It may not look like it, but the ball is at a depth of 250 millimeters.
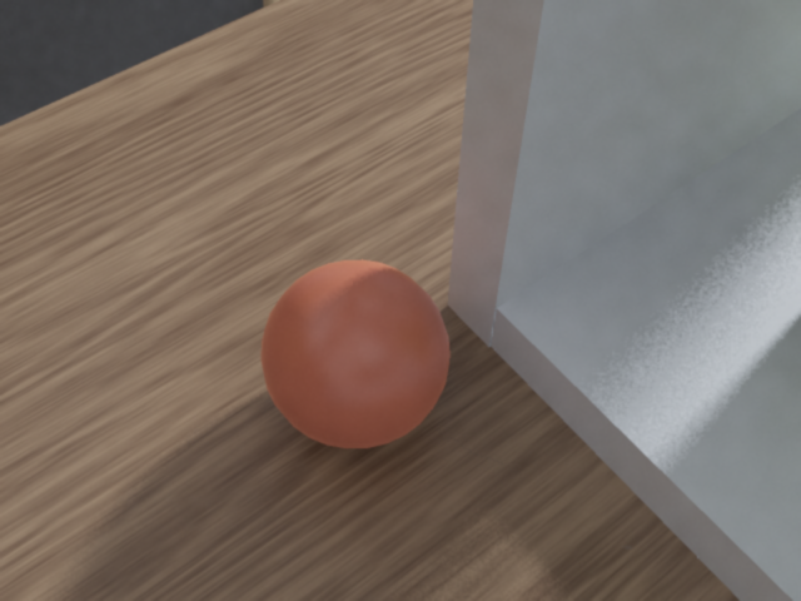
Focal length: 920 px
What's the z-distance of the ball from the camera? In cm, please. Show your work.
Distance from the camera = 25.0 cm (your figure)
Answer: 25.0 cm
